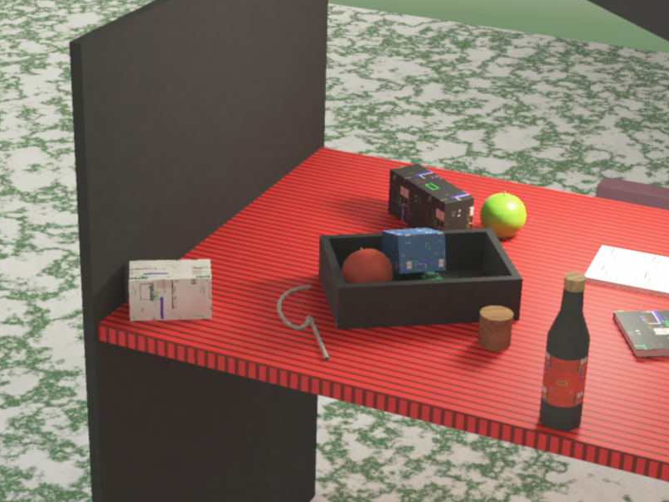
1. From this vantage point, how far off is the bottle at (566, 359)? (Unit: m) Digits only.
2.1
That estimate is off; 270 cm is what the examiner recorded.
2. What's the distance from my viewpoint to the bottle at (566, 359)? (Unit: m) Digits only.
2.7
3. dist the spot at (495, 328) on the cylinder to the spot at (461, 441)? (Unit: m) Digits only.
1.86
